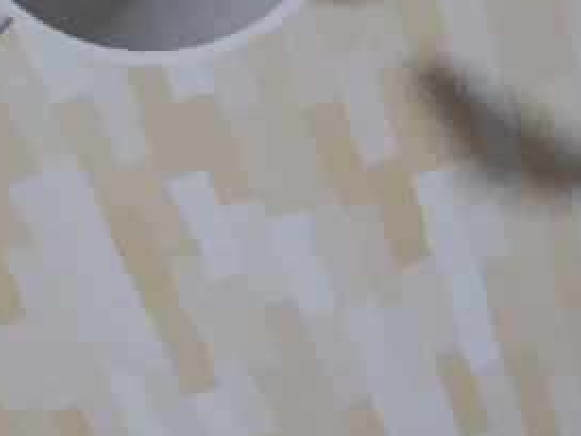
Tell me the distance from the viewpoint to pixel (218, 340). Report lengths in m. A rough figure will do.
roughly 0.38 m
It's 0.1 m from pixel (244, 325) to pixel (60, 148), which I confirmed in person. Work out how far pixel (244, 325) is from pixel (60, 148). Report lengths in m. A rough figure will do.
0.1 m
